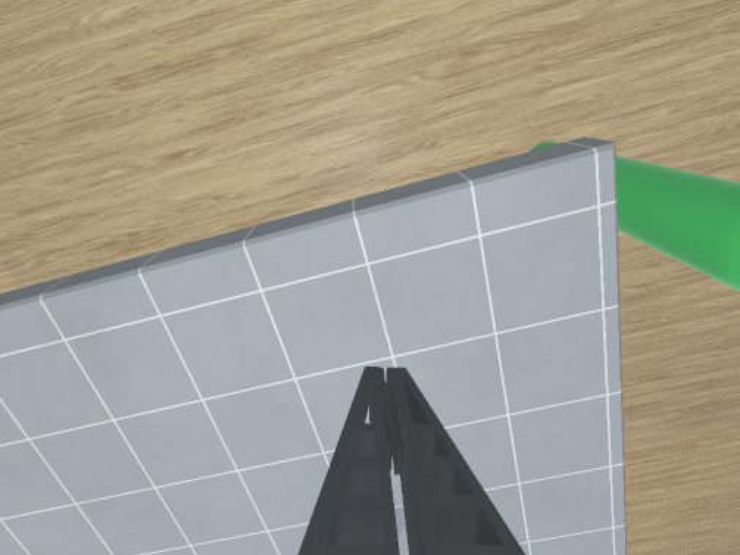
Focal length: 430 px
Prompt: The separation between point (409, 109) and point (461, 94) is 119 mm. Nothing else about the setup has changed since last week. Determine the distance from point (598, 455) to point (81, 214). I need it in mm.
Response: Roughly 1202 mm.

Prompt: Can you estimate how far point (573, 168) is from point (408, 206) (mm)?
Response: Roughly 87 mm.

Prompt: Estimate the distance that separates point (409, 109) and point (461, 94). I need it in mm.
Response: 119 mm.

